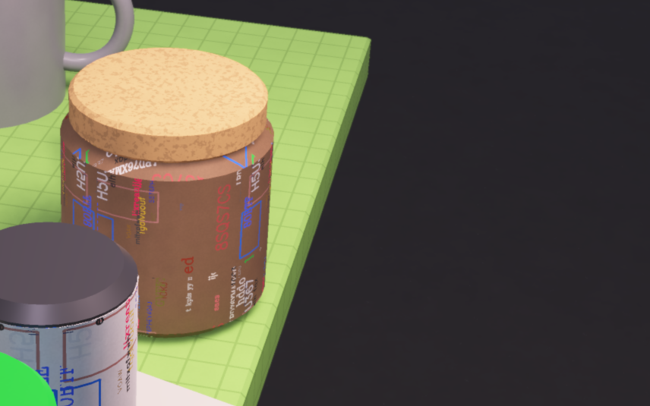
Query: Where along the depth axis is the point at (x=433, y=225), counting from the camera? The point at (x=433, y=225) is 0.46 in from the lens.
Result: I think there's been a mix-up: it looks like 97.8 in, not 0.46 in.
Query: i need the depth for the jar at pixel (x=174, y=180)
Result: about 24.3 in
